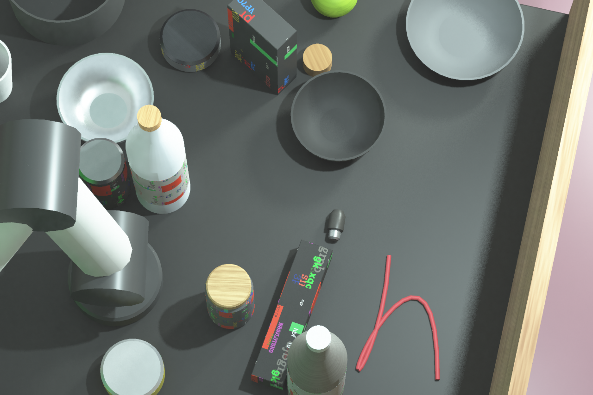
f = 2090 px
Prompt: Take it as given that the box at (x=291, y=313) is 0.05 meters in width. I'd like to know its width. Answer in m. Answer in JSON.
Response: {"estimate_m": 0.05}

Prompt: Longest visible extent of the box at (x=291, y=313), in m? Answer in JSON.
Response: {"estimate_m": 0.22}

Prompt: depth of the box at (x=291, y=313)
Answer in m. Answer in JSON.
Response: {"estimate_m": 3.05}

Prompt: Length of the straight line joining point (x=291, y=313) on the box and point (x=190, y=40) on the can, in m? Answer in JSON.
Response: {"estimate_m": 0.45}

